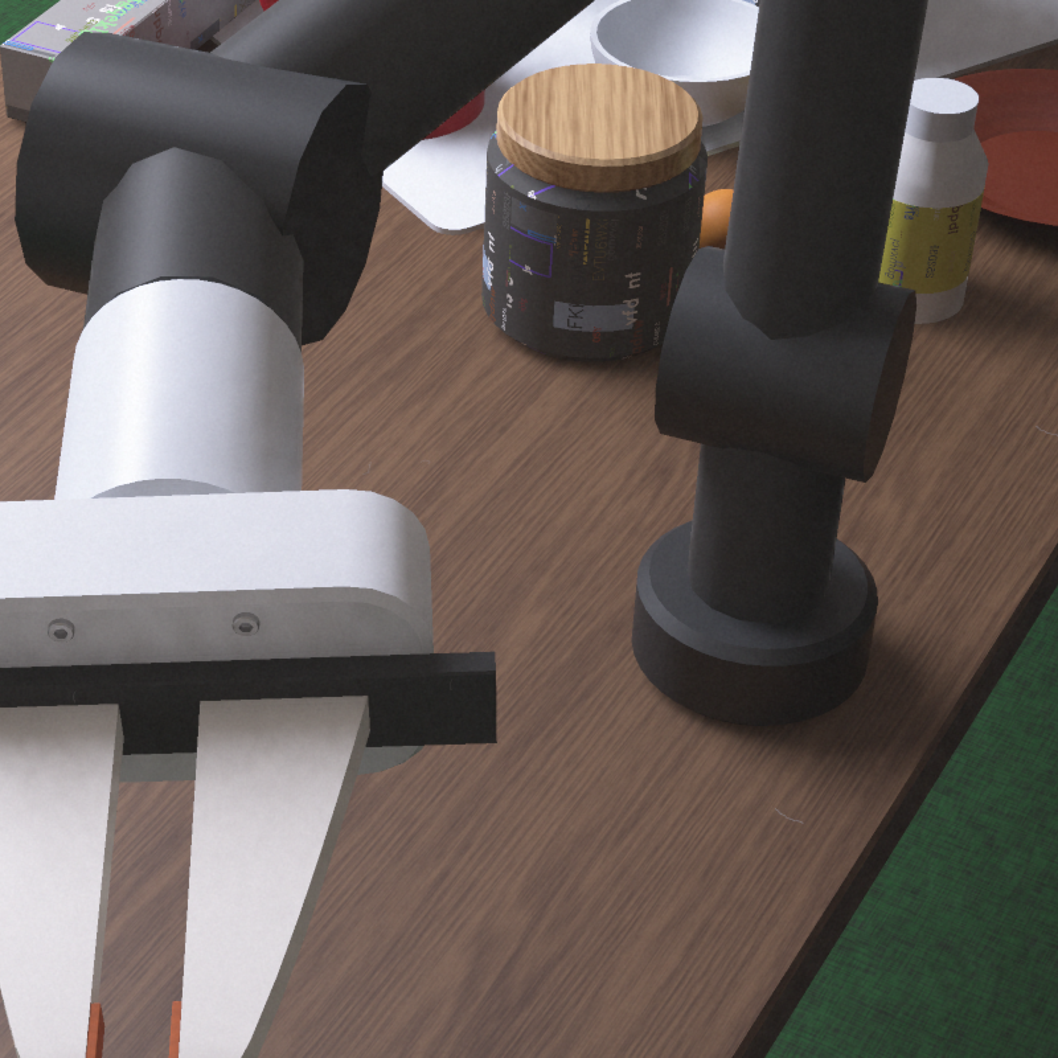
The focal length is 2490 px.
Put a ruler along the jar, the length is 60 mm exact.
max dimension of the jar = 60 mm
